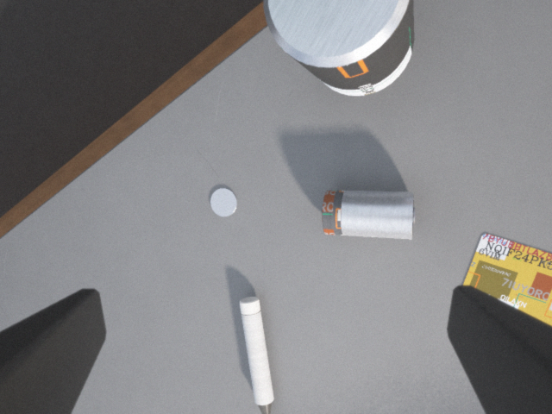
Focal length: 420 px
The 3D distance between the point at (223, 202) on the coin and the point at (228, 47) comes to 0.758 meters.
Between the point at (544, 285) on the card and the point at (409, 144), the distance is 0.132 meters.
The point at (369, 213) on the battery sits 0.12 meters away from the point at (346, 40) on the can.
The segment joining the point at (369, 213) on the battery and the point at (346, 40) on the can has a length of 0.12 meters.
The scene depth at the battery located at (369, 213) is 0.28 meters.
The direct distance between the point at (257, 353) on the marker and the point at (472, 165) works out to 0.216 meters.
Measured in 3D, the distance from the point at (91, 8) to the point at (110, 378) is 0.59 meters.
